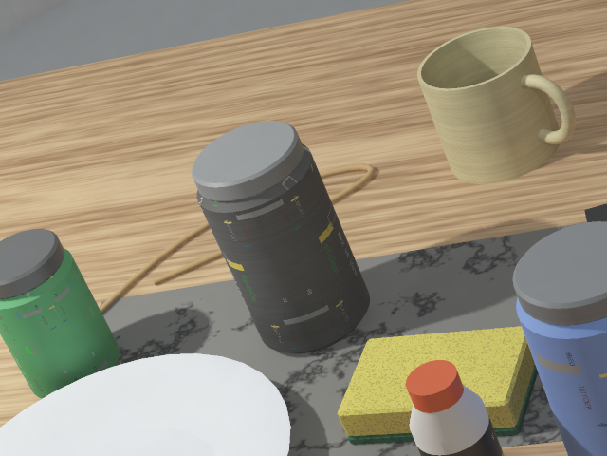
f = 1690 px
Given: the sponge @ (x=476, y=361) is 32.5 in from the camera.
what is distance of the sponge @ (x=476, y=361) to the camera 32.5 in
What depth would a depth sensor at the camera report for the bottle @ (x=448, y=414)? 29 in
